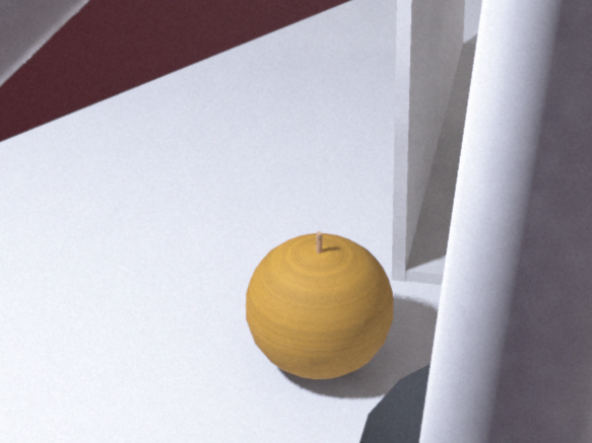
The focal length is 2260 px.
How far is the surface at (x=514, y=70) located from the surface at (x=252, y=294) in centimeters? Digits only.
36.2
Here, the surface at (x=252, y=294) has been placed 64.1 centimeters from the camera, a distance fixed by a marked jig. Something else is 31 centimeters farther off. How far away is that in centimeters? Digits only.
95.1
